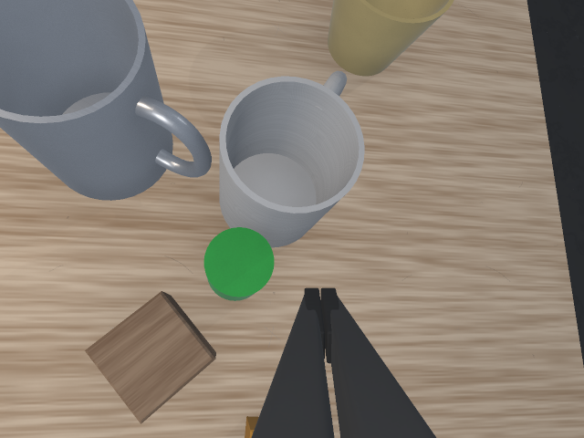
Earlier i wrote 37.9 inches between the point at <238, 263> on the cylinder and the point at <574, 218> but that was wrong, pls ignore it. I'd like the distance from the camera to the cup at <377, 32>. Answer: 10.6 inches
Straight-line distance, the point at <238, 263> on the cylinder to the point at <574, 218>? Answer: 45.9 inches
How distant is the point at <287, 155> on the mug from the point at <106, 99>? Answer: 5.7 inches
